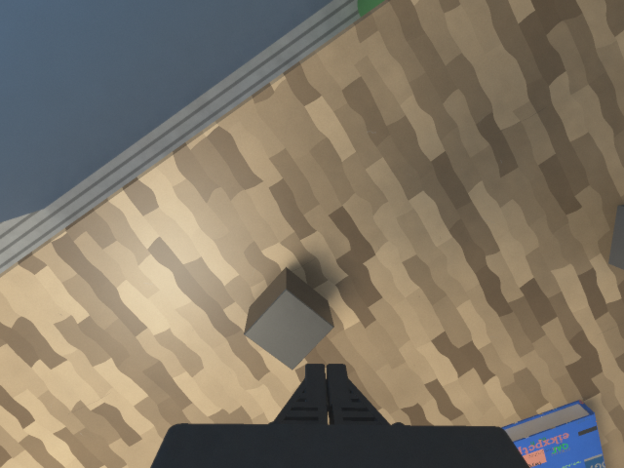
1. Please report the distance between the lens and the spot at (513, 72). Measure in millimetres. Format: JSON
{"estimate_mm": 221}
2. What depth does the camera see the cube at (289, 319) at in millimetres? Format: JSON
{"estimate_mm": 212}
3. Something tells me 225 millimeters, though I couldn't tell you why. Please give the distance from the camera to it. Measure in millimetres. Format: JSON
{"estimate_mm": 212}
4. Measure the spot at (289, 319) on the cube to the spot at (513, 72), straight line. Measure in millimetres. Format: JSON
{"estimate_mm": 188}
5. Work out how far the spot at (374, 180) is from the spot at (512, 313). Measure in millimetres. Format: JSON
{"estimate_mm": 132}
